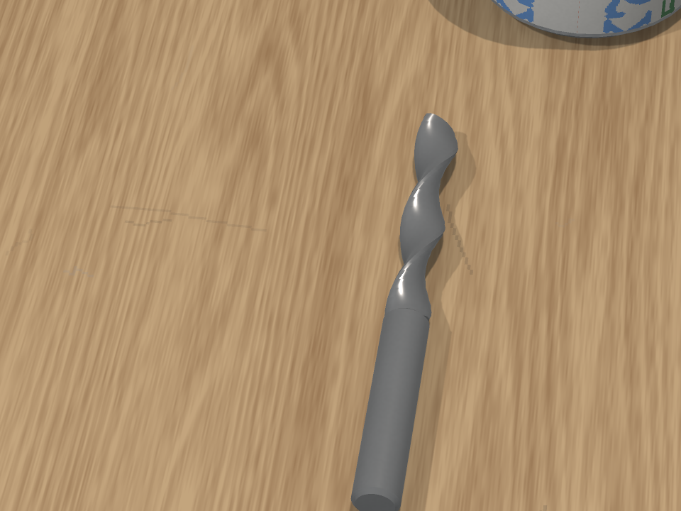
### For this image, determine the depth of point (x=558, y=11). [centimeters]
46 cm

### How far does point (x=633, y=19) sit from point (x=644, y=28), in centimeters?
0.5 cm

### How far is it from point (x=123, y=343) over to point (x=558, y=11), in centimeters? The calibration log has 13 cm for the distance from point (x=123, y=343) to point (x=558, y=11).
13 cm

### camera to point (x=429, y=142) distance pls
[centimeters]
45.4 cm

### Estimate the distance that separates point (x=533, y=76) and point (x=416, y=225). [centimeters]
6 cm

